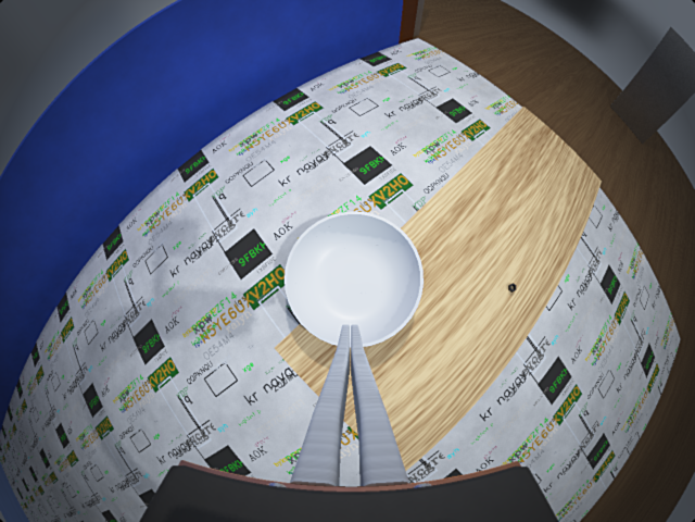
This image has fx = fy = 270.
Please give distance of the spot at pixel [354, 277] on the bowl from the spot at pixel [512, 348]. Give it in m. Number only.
0.206

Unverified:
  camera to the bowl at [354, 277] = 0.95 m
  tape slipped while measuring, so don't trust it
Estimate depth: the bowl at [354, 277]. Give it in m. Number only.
0.29

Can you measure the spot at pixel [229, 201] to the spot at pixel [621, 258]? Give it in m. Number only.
0.627

